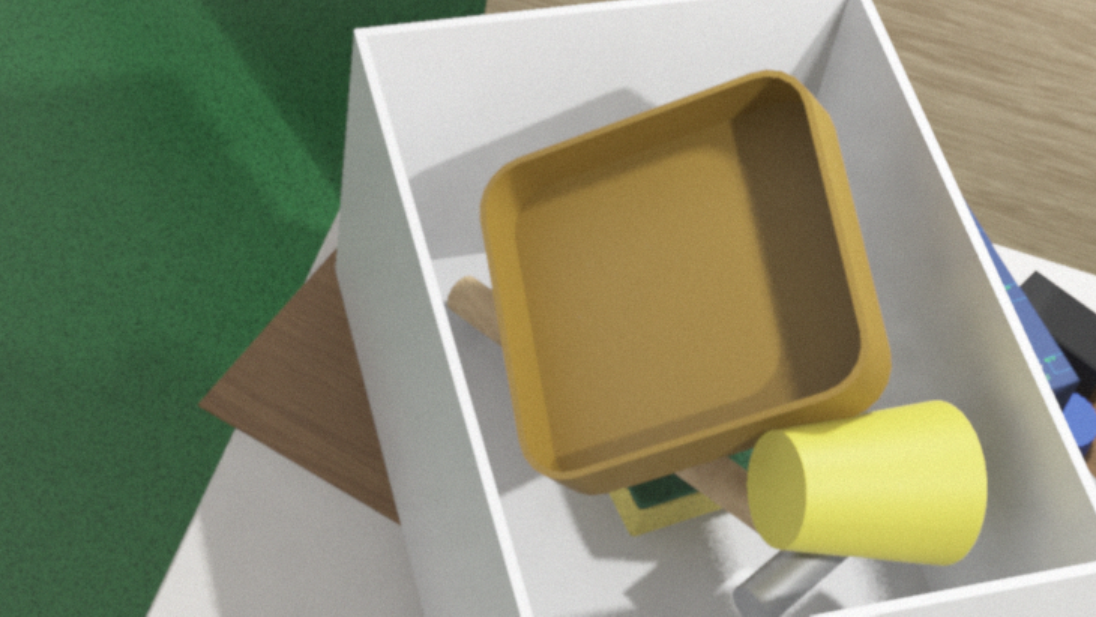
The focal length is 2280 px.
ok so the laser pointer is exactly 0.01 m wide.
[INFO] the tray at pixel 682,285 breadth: 0.2 m
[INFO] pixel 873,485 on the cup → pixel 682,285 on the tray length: 0.17 m
